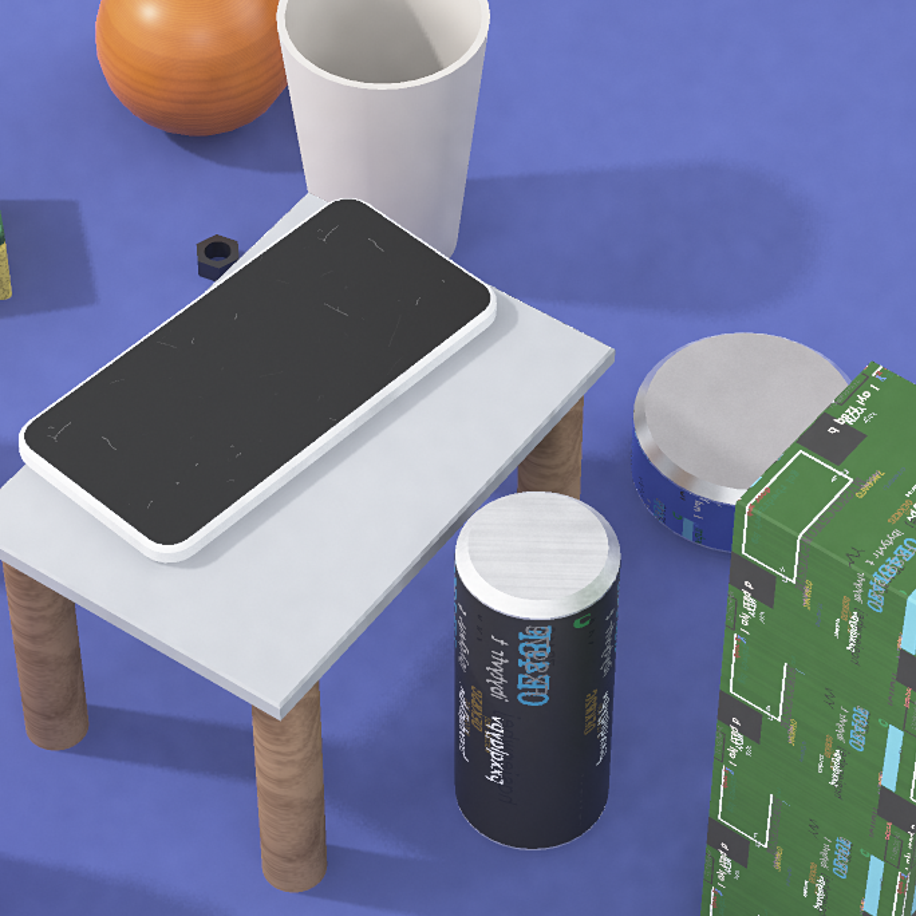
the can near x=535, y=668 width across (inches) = 2
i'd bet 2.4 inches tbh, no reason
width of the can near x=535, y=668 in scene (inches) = 2
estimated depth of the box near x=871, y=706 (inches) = 45.1
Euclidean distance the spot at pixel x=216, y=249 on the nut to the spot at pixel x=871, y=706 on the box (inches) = 17.6
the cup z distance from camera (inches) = 58.1
